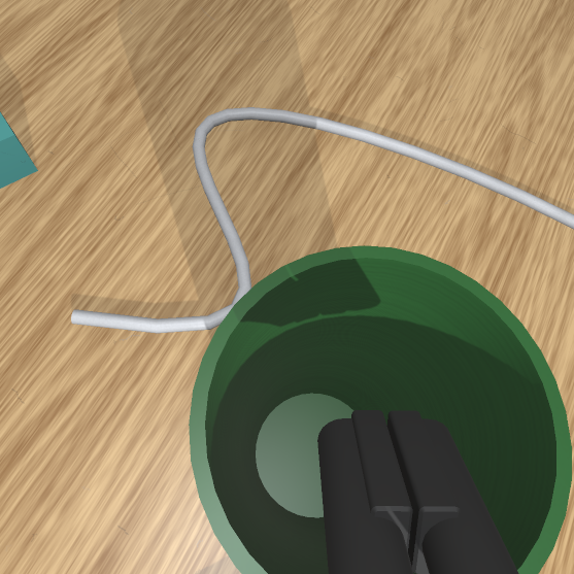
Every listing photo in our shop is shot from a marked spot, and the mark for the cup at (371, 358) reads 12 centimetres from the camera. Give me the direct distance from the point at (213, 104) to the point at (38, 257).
8.8 centimetres.

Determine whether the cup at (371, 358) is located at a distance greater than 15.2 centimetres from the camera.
No.

